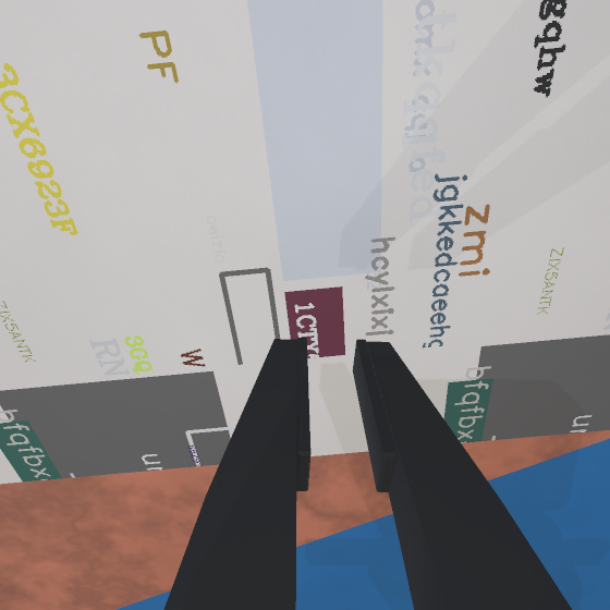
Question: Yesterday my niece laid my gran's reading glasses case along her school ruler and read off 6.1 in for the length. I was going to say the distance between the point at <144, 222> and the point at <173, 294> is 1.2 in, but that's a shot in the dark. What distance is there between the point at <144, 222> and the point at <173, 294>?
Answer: approximately 0.9 in

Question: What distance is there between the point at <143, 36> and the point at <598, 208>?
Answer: approximately 5 in

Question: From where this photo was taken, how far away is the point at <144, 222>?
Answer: approximately 4.1 in

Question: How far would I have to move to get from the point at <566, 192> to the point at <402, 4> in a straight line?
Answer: approximately 2.6 in

